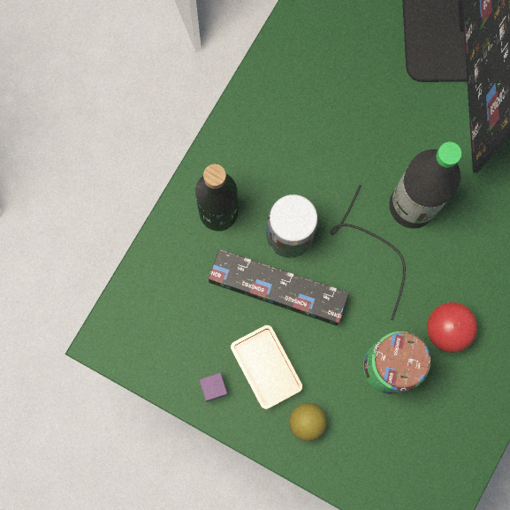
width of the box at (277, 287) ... 5cm
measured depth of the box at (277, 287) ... 158cm
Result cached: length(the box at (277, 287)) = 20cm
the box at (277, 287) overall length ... 20cm
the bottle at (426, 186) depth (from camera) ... 140cm
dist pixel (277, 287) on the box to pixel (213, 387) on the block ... 17cm
